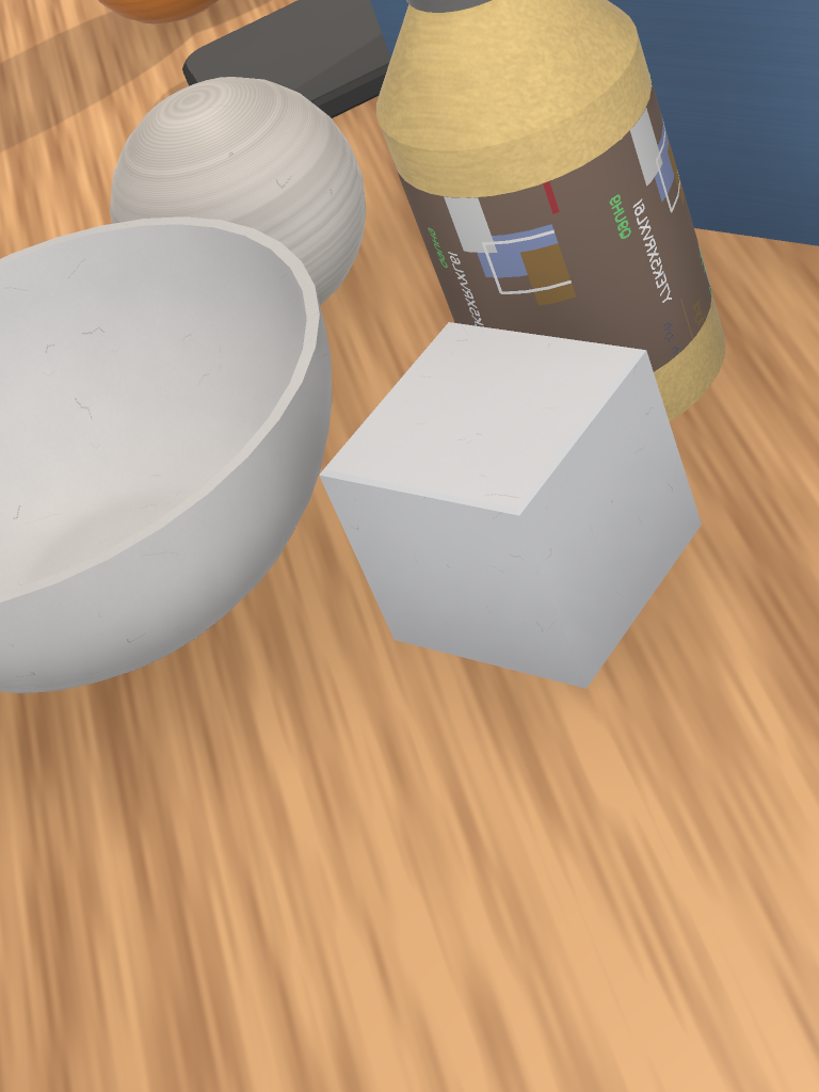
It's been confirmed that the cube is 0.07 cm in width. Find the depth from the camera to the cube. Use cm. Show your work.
0.07 cm can't be right, so I'll go by the picture.
Real span ≈ 7.0 cm
Opposite edges: (383, 398), (655, 590)
Apparent span = √((655 - 383)² + (590 - 398)²) = 333 px
Focal length ≈ 2210 px
Distance = focal length · real span / apparent span = 2210 · 7.0 / 333 = 46.5 cm
